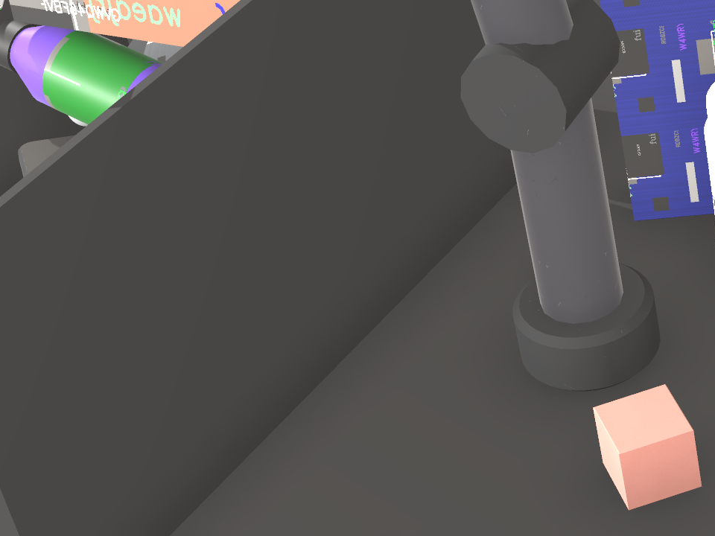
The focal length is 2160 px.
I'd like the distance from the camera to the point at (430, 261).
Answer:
Close to 1189 millimetres.
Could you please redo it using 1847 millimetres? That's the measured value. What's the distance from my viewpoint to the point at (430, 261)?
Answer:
The camera is 1847 millimetres from the point at (430, 261).
